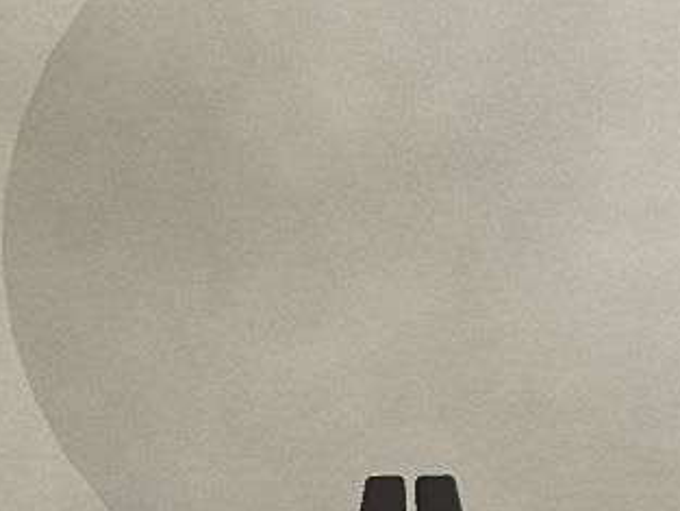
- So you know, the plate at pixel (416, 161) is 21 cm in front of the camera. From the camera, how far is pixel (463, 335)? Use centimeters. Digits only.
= 22
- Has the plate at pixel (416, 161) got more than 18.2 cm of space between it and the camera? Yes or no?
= yes
